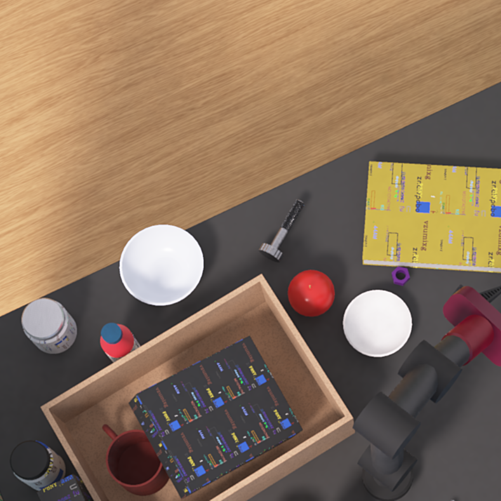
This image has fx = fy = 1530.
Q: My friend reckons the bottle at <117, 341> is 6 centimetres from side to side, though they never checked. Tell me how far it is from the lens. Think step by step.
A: True size ≈ 4.8 cm
Endpoints: (103, 349), (130, 331)
Apparent size = √((130 - 103)² + (349 - 331)²) = 32 px
Distance from the camera = focal length × true size / apparent size = 1530 × 4.8 / 32 = 229.5 cm
